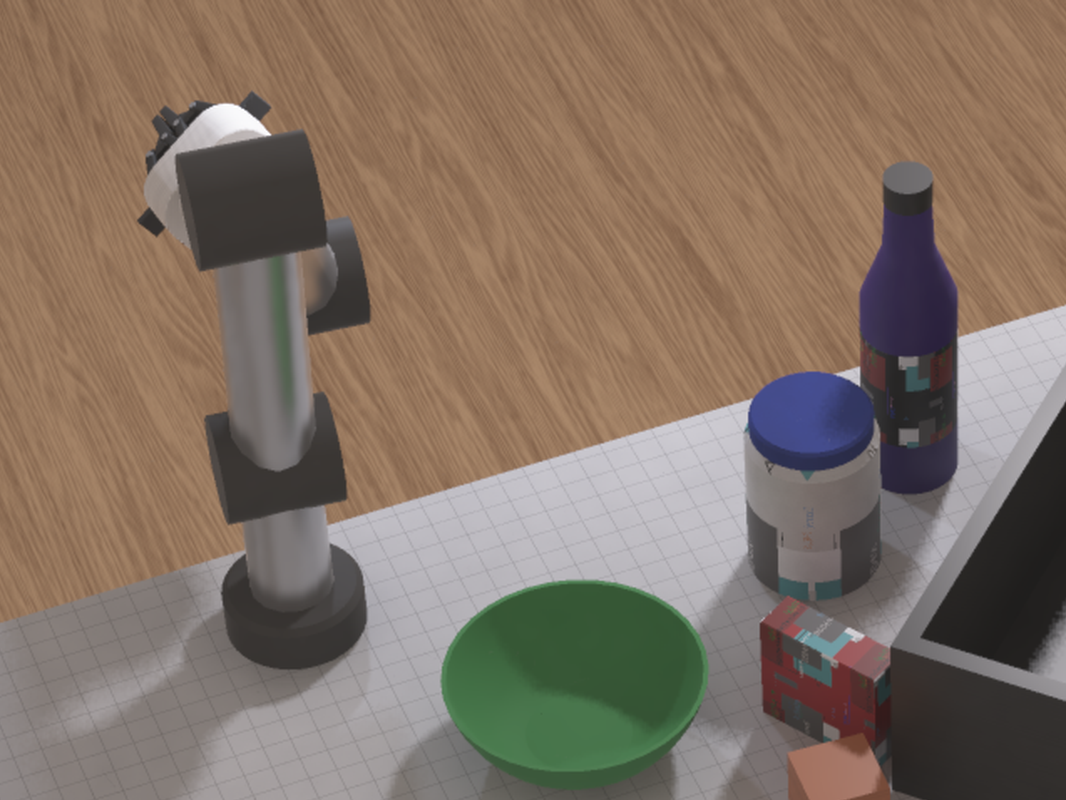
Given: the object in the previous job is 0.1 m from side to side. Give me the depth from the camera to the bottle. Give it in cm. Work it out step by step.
True size ≈ 5.9 cm
Edges: (861, 327), (958, 327)
Size in pixels = 958 − 861 = 97 px
Focal length ≈ 5030 px
Depth = focal length × true size / size in pixels = 5030 × 5.9 / 97 = 305.9 cm
